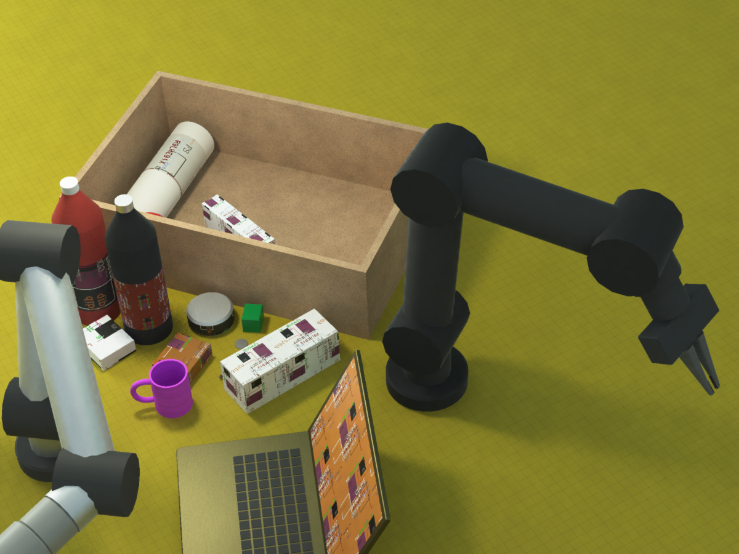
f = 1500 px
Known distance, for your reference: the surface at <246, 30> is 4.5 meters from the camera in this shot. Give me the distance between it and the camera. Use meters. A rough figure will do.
4.5
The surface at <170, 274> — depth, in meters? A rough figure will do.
3.7
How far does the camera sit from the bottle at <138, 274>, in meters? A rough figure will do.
3.4
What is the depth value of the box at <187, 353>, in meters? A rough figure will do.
3.5
